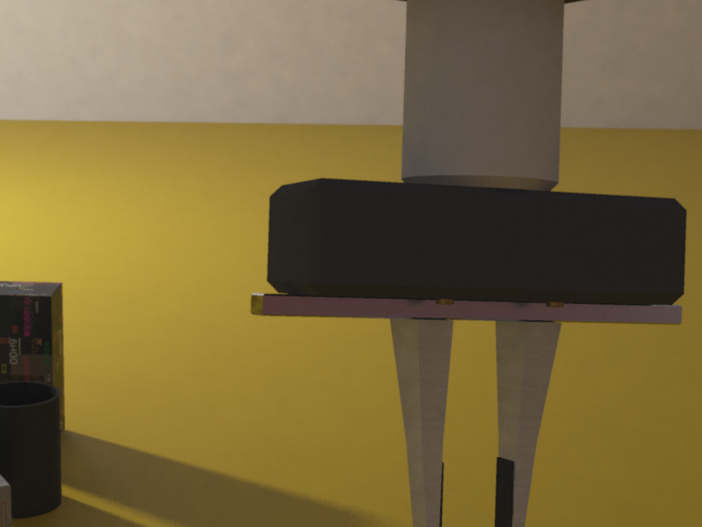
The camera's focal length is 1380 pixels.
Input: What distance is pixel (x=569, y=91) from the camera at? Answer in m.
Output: Estimated at 4.422 meters.
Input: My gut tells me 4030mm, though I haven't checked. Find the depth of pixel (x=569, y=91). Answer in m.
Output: Close to 4.422 meters.
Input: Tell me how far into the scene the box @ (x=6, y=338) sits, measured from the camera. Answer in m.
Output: Looks like 1.433 meters.
